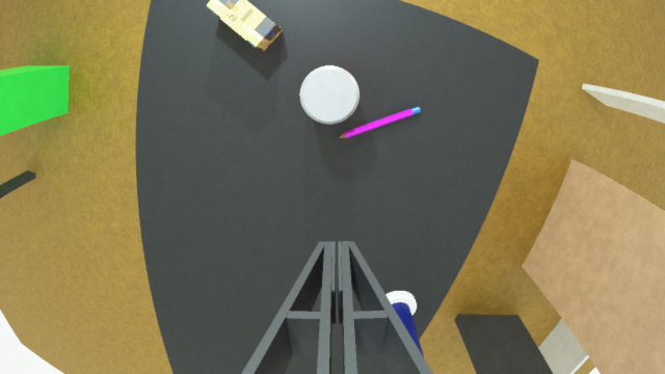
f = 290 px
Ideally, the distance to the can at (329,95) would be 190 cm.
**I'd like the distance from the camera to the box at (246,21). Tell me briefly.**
The depth is 34.9 cm.

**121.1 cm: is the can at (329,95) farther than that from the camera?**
no

